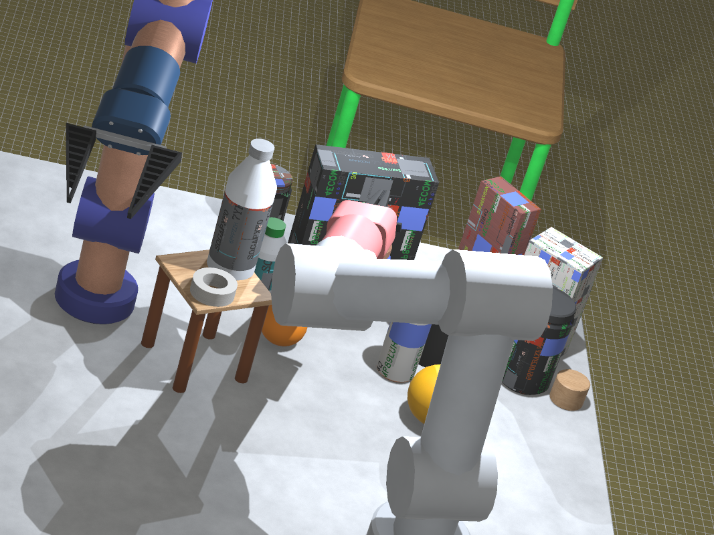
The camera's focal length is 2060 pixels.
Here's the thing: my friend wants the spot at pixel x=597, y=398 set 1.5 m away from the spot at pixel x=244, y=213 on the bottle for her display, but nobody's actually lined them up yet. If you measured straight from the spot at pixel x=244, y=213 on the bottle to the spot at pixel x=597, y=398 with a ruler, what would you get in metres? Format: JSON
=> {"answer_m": 1.68}
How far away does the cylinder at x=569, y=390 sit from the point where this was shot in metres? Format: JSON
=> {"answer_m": 2.78}
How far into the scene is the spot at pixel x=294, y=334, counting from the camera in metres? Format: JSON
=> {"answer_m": 2.72}
